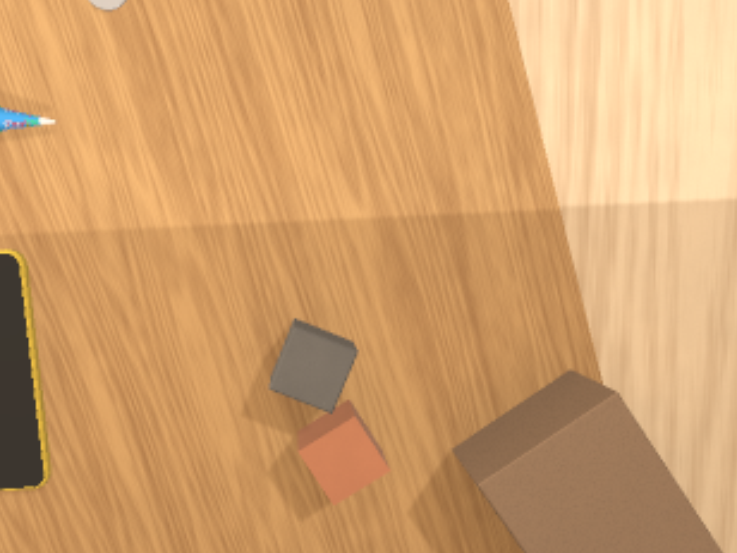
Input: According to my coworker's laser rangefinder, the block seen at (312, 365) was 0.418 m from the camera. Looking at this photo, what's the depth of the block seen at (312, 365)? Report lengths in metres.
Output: 0.418
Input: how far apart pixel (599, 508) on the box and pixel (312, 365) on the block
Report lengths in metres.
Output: 0.209
